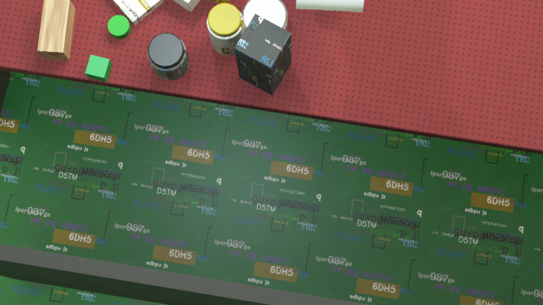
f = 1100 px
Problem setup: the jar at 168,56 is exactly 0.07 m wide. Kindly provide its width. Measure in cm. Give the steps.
True span = 7.0 cm (from the question)
There's nothing to calculate: the width is 7.0 cm.
